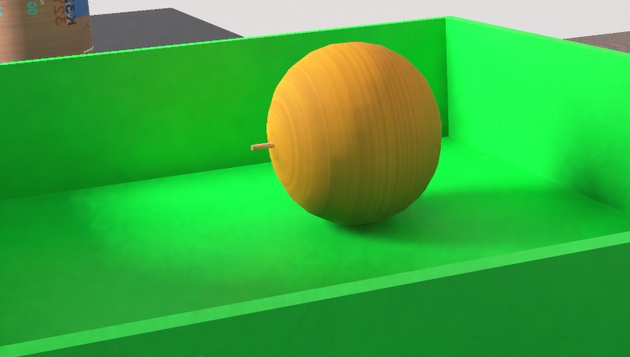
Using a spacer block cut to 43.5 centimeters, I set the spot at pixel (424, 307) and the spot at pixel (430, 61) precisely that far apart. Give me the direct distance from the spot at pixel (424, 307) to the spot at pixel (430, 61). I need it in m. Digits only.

0.435

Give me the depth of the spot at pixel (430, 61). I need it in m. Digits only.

0.662

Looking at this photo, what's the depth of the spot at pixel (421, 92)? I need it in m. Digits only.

0.488

